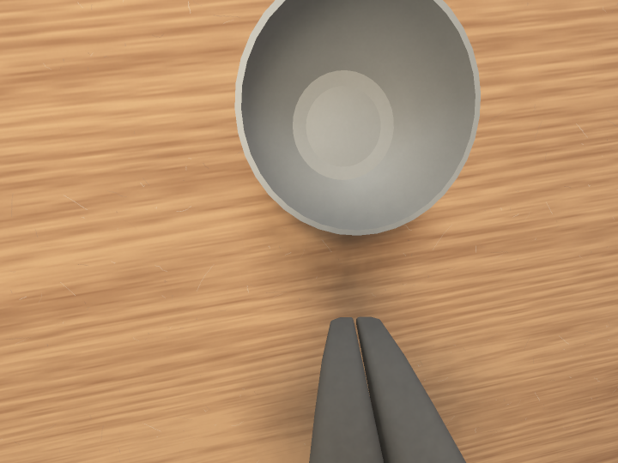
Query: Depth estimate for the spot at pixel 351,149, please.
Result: About 176 millimetres.
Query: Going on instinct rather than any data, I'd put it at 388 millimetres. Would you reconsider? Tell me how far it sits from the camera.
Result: About 176 millimetres.
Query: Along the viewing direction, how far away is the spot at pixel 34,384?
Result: About 189 millimetres.
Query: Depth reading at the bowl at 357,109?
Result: About 171 millimetres.
